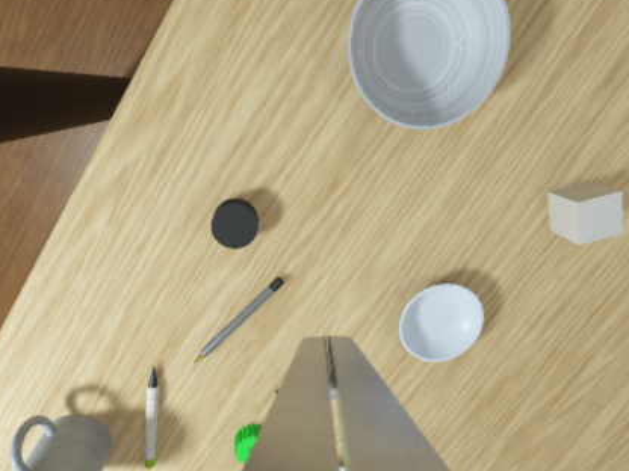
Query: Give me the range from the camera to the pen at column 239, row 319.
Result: It's about 471 millimeters away.
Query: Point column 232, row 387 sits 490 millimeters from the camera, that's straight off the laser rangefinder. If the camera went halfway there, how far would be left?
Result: That comes to 245 millimeters.
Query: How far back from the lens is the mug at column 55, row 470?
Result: 410 millimeters.
